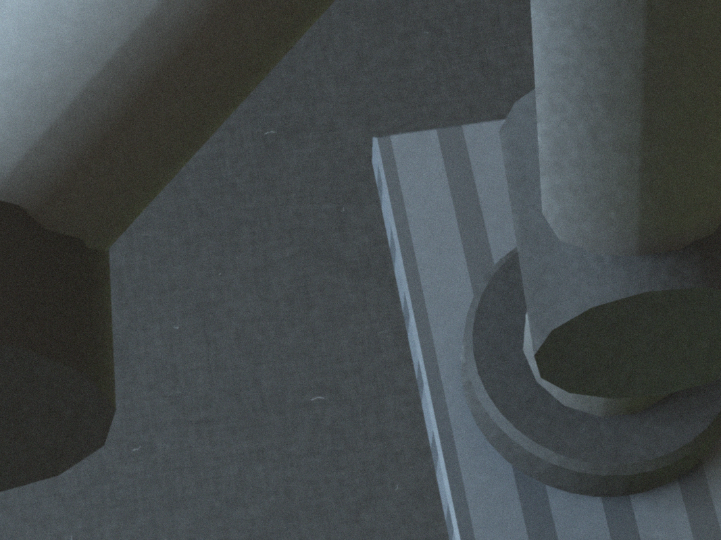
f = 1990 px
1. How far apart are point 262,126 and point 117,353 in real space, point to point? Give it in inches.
11.1 in
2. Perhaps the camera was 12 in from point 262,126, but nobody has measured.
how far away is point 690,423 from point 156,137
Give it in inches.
19.4 in
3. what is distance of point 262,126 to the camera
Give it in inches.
77.4 in
